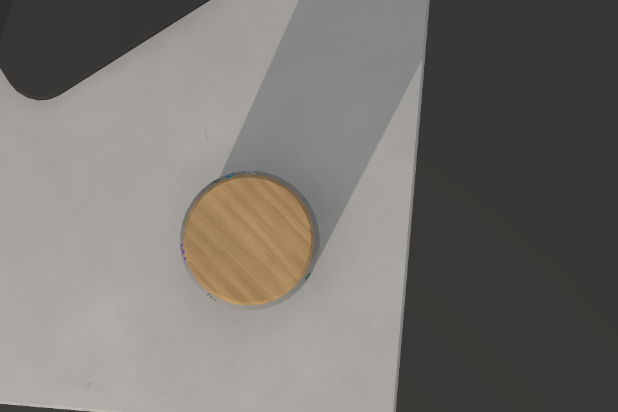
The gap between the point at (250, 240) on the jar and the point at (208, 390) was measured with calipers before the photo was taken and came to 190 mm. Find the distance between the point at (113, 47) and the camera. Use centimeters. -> 112.5 cm
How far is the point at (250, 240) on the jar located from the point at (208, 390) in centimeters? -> 19 cm
